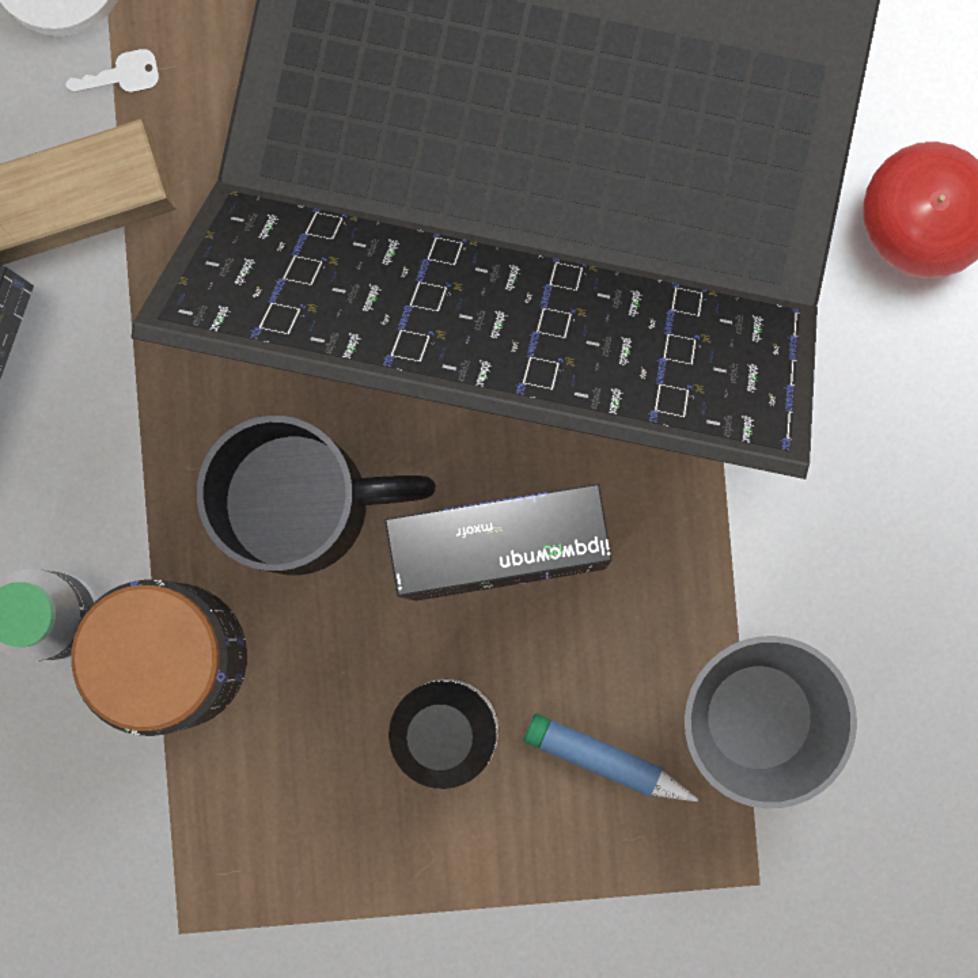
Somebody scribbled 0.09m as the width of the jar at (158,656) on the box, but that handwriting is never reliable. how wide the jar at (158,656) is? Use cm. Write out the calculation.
Depth ≈ 136.8 cm
Endpoints: (158, 580), (158, 734)
Apparent size = 734 − 580 = 154 px
Focal length ≈ 3000 px
Actual size = depth × apparent size ÷ focal length = 136.8 × 154 ÷ 3000 = 7.0 cm
